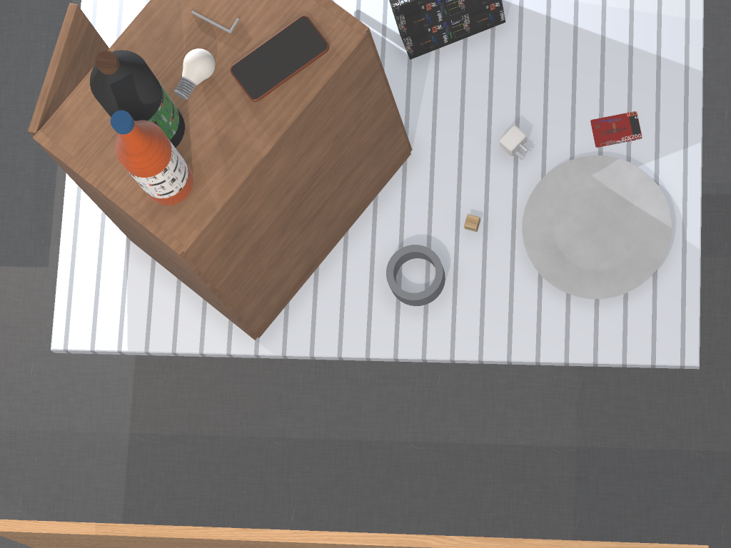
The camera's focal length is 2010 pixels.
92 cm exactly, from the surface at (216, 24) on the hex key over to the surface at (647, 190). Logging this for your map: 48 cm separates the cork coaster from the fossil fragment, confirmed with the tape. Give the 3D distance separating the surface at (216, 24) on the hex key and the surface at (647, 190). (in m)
0.92 m.
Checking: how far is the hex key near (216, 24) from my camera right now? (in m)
3.12 m.
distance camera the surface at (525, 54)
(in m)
3.71 m.
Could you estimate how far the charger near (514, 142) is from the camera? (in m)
3.64 m.
